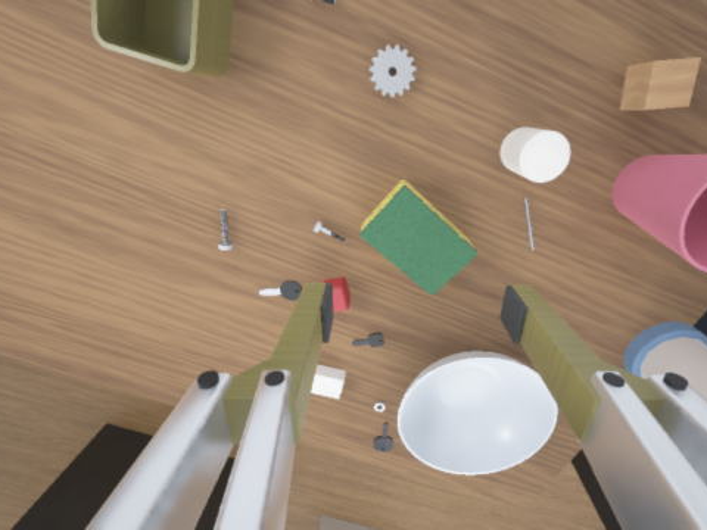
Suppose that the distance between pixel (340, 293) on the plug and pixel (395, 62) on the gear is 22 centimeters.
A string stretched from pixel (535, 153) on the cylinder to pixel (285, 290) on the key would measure 28.6 centimeters.
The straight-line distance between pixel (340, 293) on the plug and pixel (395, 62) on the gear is 22 centimeters.
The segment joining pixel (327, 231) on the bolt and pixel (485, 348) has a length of 23.6 centimeters.
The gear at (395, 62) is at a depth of 30 centimeters.
